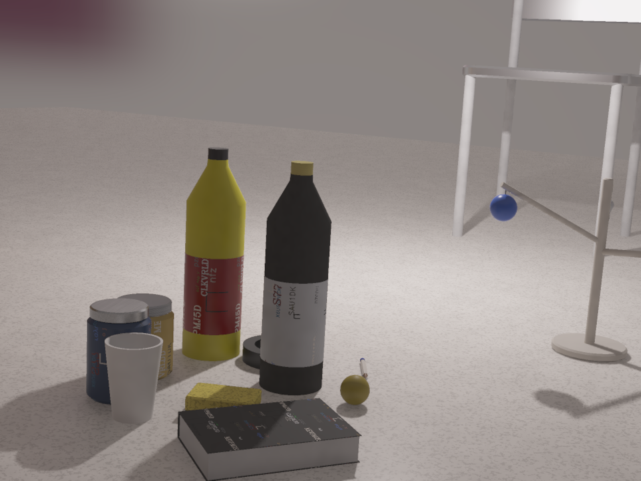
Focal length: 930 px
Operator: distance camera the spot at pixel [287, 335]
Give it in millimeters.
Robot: 1241 mm
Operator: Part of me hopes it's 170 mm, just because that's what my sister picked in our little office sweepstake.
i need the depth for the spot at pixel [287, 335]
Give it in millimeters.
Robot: 1241 mm
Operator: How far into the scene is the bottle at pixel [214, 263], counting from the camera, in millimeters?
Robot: 1351 mm
